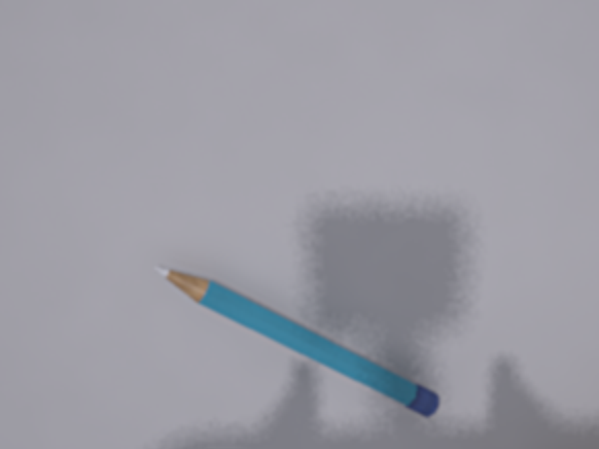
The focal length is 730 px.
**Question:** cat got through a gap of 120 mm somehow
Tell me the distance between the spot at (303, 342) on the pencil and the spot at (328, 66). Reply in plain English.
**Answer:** A string stretched from the spot at (303, 342) on the pencil to the spot at (328, 66) would measure 72 mm.

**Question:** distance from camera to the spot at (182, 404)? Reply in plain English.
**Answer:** The depth at the spot at (182, 404) is 211 mm.

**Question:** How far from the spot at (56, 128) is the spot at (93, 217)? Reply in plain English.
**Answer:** In the real scene, the spot at (93, 217) and the spot at (56, 128) are separated by 23 mm, point to point.

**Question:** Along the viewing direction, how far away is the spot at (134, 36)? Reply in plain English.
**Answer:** Relative to the camera, the spot at (134, 36) sits at a depth of 168 mm.

